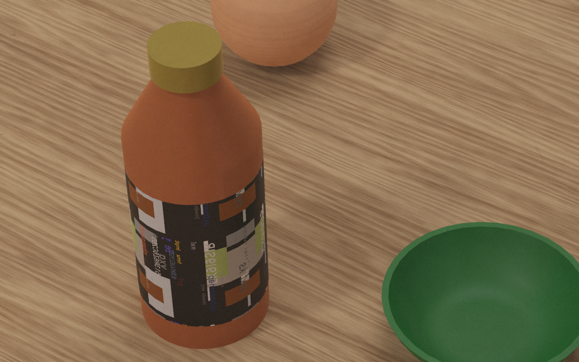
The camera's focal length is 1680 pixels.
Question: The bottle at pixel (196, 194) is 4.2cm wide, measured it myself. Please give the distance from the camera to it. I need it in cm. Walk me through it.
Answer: True size ≈ 4.2 cm, as given
Edge pixels: (127, 188), (264, 181)
Size in pixels = √((264 - 127)² + (188 - 181)²) = 137 px
Distance from the camera = focal length · true size / size in pixels = 1680 · 4.2 / 137 = 51.5 cm
